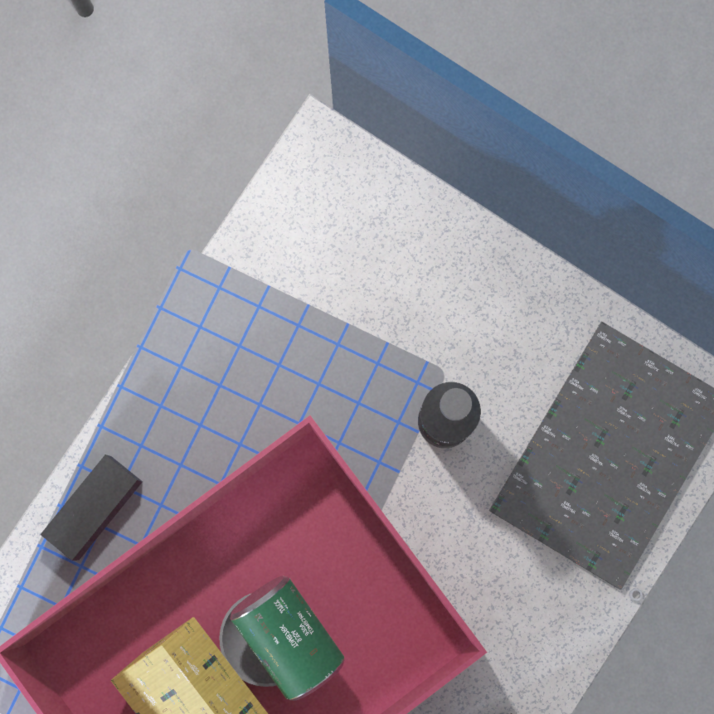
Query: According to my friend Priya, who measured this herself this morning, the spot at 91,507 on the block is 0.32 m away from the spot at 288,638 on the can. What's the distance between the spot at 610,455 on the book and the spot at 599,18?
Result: 1.32 m
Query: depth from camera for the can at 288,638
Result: 2.04 m
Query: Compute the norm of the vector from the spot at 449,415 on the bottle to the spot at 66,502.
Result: 0.55 m
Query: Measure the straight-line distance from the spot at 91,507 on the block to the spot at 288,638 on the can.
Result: 0.32 m
